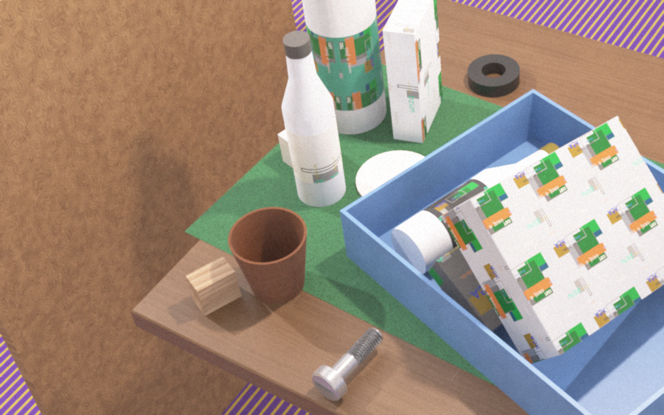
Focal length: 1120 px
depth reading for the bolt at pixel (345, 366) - 116.1 cm.
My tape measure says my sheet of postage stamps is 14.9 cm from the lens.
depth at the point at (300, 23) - 301.3 cm.
